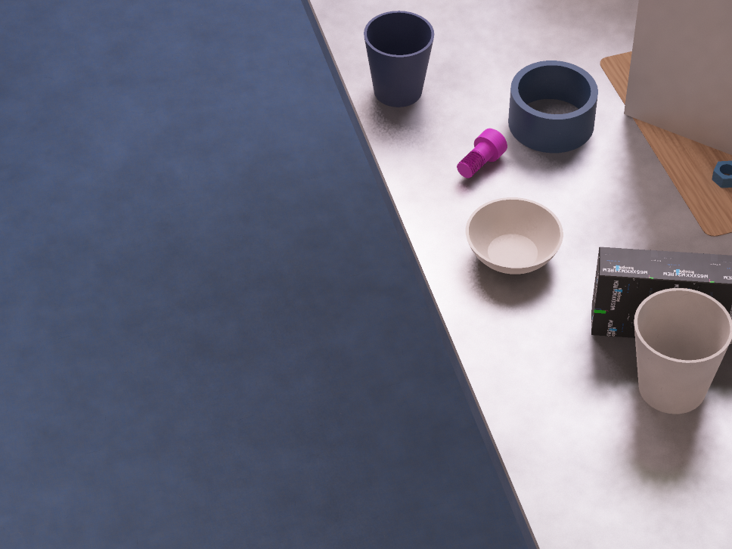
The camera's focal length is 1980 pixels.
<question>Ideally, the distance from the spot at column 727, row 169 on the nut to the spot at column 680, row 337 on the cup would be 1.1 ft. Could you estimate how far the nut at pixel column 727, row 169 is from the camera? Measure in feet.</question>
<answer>The nut at pixel column 727, row 169 sits 6.7 ft from the camera.</answer>
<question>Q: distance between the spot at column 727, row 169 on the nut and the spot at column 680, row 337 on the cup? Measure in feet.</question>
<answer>A straight line from the spot at column 727, row 169 on the nut to the spot at column 680, row 337 on the cup would be 0.9 ft long.</answer>
